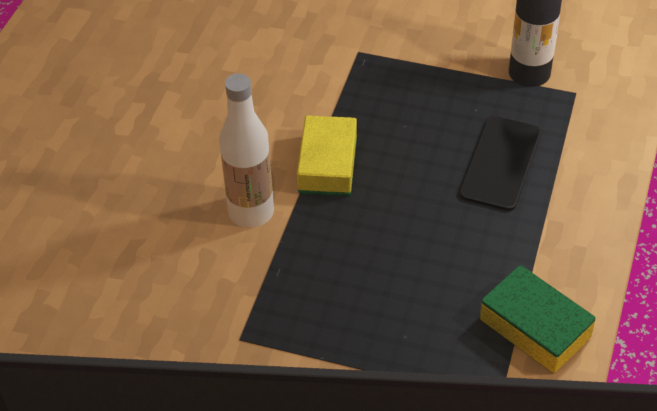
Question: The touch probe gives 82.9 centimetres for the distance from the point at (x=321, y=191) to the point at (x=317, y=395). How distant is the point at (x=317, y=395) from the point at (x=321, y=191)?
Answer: 82.9 centimetres.

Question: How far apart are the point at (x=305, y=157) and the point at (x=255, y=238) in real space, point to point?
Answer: 15.1 centimetres.

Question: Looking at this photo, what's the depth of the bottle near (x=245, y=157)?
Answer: 187.4 centimetres.

